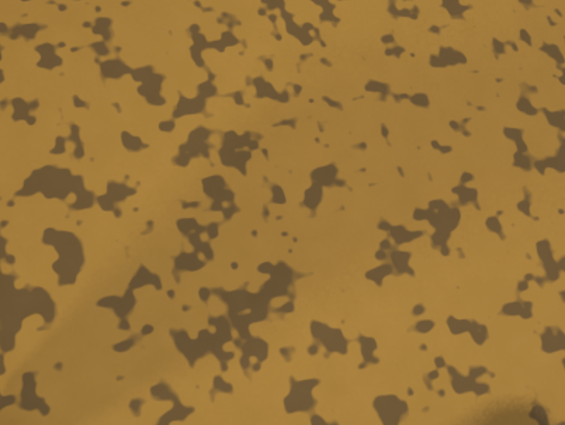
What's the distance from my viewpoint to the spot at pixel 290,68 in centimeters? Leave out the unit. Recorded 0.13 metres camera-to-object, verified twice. 13
